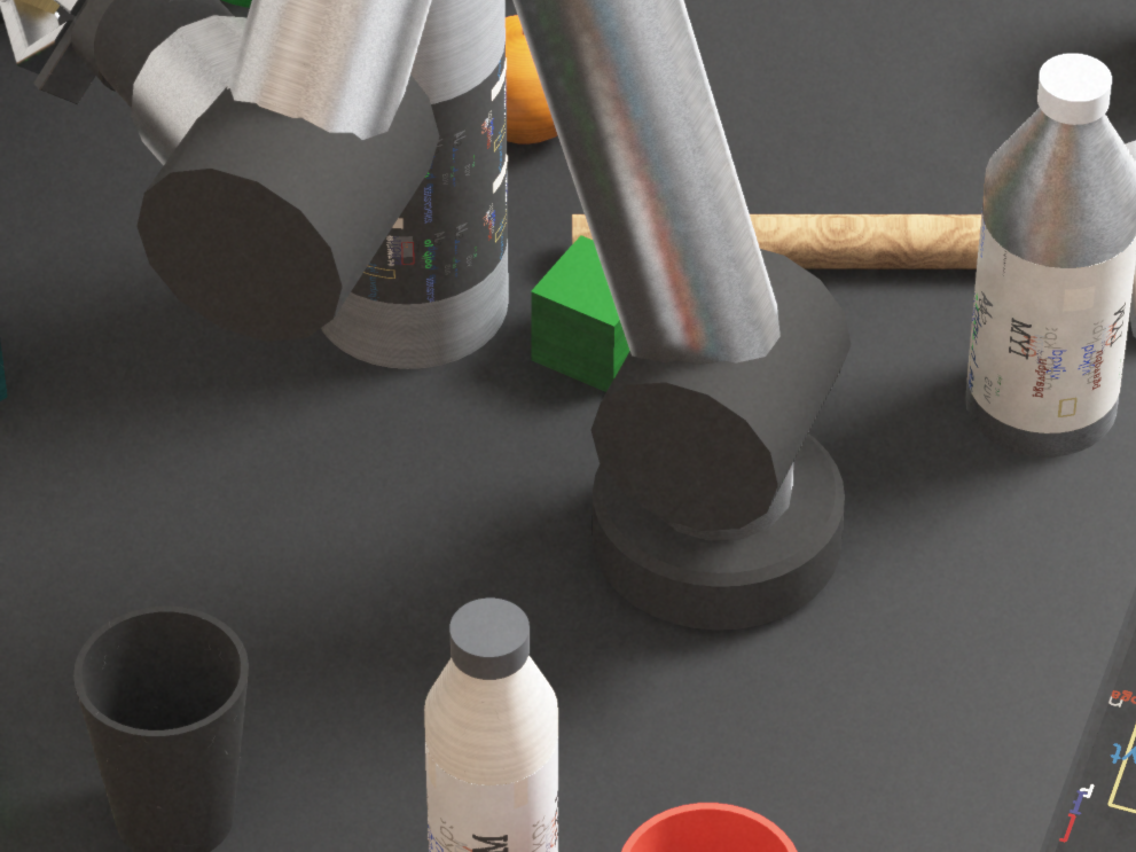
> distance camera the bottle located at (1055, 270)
around 1.92 m
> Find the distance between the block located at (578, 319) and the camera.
around 2 m
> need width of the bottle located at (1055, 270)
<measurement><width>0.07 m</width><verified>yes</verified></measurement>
0.07 m
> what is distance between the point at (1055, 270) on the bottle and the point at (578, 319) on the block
around 0.23 m
